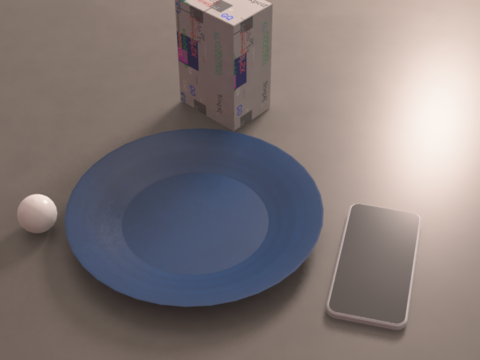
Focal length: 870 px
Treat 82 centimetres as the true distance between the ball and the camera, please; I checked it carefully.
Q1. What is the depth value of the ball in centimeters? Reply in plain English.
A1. It's 82 cm away.

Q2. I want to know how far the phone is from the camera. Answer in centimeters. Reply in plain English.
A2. 80 cm from the camera.

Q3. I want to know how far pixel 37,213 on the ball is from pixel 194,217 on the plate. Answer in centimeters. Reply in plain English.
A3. I get 15.1 cm.

